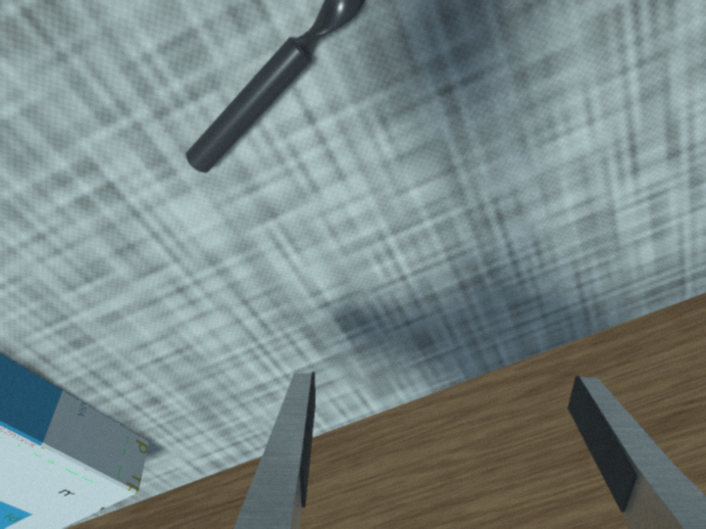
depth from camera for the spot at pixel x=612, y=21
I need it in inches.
Around 5 in.
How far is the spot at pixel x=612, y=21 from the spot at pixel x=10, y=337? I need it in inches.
They're about 7.6 in apart.
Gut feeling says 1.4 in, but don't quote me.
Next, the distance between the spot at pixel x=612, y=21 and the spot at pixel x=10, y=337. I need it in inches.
They're about 7.6 in apart.
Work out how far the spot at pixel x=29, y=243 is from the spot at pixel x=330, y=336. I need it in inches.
~3.7 in
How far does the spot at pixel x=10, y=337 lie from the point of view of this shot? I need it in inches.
Around 6.6 in.
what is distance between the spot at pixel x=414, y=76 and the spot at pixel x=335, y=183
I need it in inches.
approx 1.4 in
